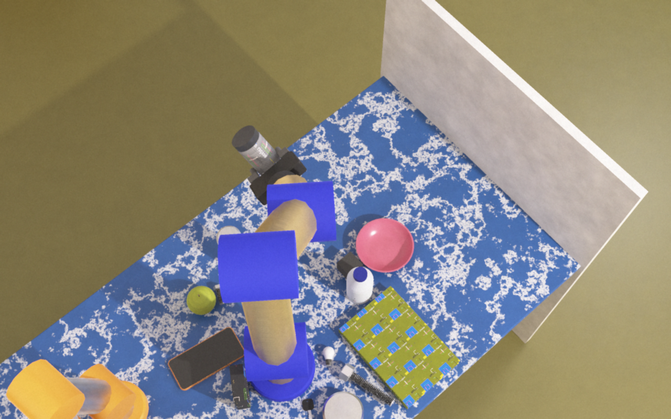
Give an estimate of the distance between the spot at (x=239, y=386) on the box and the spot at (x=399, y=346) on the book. approximately 0.35 meters
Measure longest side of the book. approximately 0.22 meters
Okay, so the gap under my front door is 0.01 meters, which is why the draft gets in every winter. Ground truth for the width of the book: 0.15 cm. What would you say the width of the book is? About 0.15 meters, going by the photo. Is 0.15 cm a typo?
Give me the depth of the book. approximately 1.79 meters
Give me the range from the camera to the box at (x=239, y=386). approximately 1.69 meters
